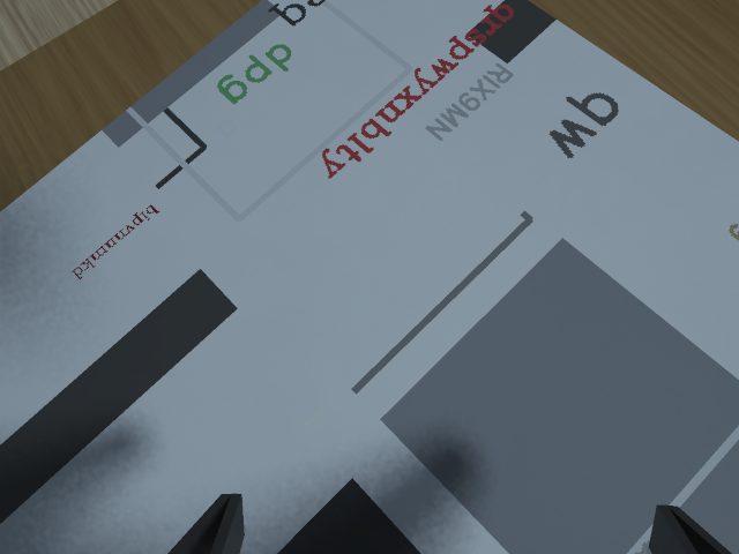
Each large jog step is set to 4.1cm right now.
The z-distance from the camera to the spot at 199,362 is 16.9cm.
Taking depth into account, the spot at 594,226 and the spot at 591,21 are 6.6cm apart.
